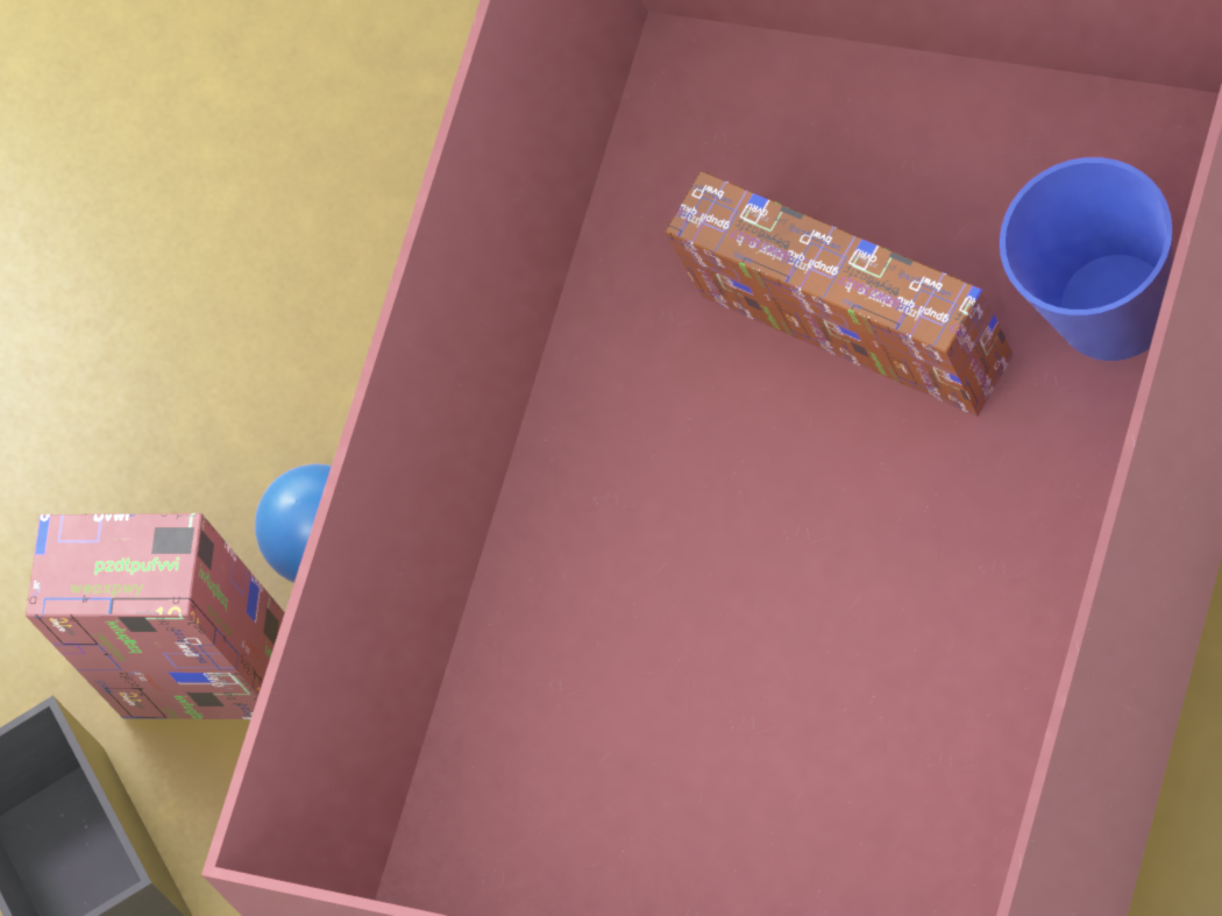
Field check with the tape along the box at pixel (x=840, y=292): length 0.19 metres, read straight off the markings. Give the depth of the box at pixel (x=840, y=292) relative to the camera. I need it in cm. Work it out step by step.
Real size ≈ 19.0 cm (as stated)
Edges: (671, 219), (1007, 364)
Apparent size = √((1007 − 671)² + (364 − 219)²) = 366 px
Focal length ≈ 5620 px
Depth = focal length × real size ÷ apparent size = 5620 × 19.0 ÷ 366 = 291.7 cm
